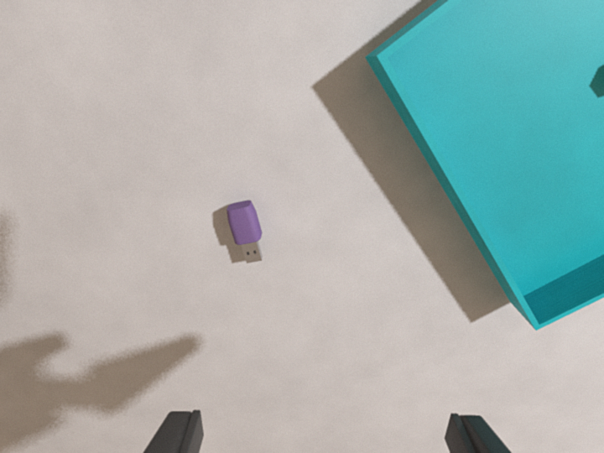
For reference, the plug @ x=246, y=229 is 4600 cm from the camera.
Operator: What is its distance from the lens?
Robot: That 4600 cm doesn't fit this picture. I'd estimate 16.7 cm.
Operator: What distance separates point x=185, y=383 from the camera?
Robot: ~22.6 cm
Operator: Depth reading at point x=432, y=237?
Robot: ~18.4 cm
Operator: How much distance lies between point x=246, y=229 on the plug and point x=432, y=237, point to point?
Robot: ~9.7 cm
